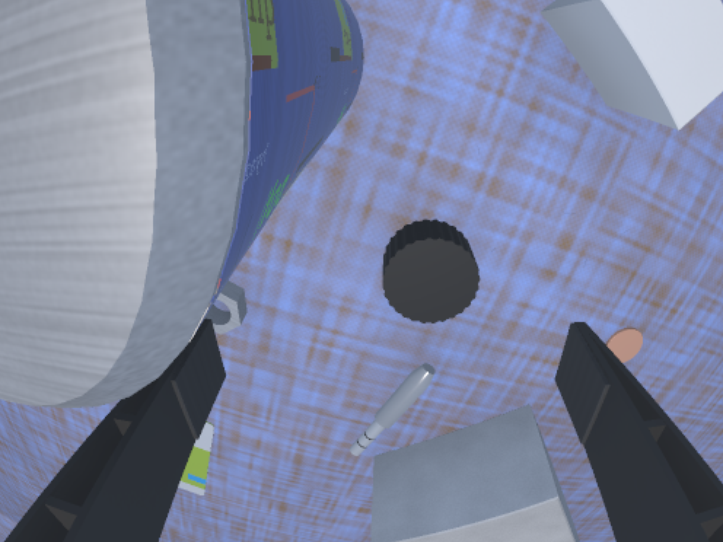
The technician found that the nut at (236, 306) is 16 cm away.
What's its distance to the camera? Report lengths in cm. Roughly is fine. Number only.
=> 16
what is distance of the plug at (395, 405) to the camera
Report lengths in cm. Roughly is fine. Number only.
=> 18
